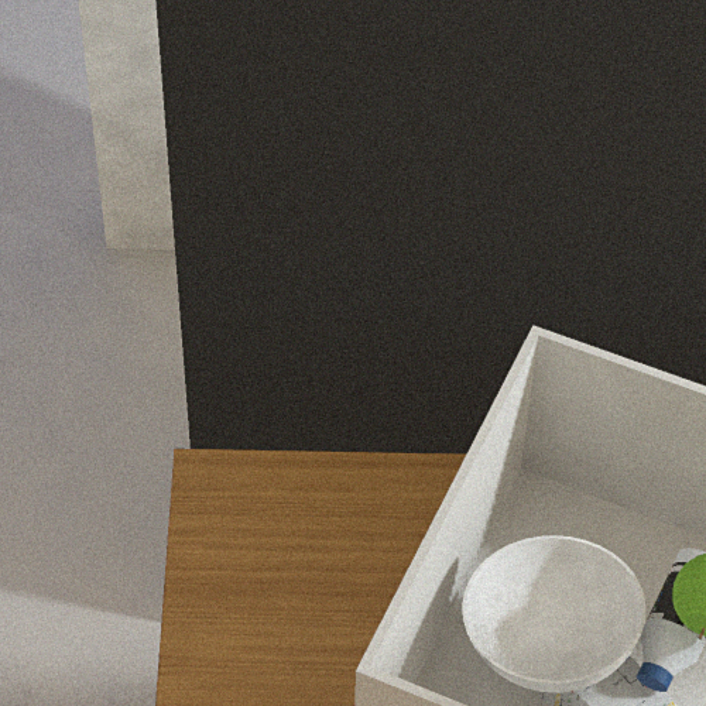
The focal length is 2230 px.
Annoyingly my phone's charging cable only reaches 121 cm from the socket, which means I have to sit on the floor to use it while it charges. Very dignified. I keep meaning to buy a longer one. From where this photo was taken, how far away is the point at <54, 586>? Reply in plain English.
301 cm or so.
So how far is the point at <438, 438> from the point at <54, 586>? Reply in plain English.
Around 68 cm, point to point.
